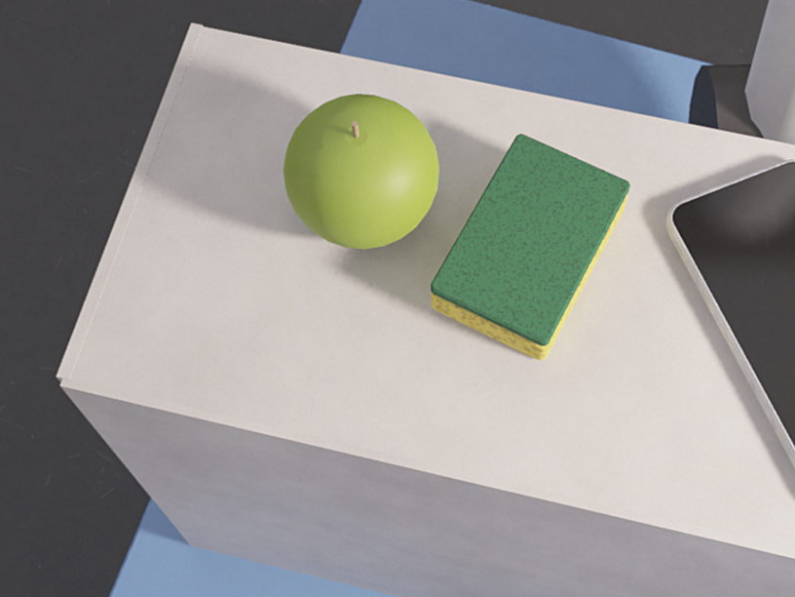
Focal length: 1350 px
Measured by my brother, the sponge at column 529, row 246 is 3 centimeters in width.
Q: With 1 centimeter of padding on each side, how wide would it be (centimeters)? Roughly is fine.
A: 5
